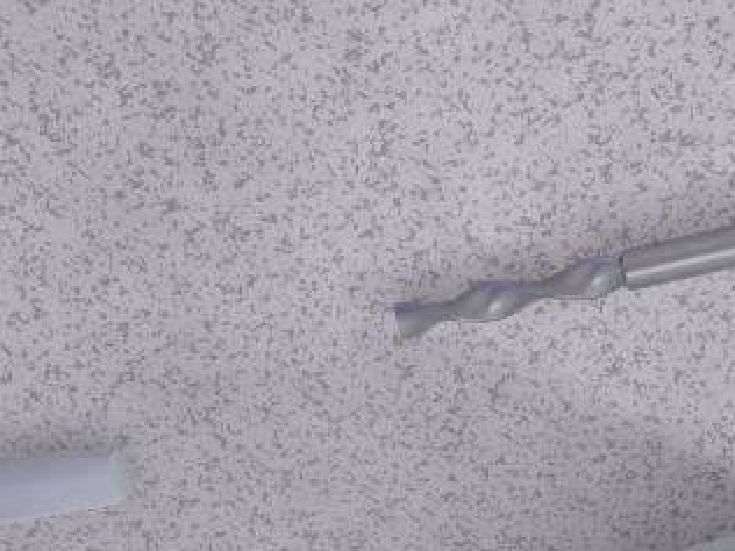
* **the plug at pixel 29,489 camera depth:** 24.5 centimetres
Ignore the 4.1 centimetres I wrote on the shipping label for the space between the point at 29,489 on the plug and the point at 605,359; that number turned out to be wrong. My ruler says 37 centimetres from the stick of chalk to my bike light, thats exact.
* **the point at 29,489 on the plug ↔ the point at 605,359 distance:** 13.3 centimetres
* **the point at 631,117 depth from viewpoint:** 19 centimetres
